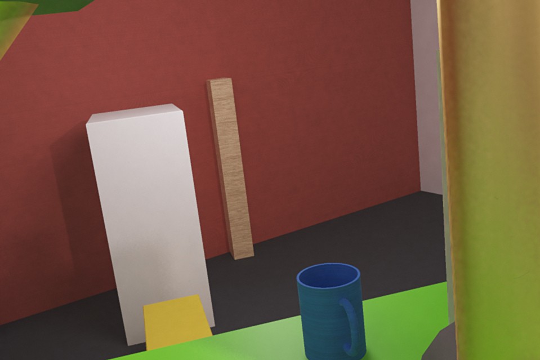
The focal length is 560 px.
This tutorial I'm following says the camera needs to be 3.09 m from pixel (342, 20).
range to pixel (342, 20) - 4.247 m.
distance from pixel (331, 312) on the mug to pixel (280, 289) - 2.586 m.
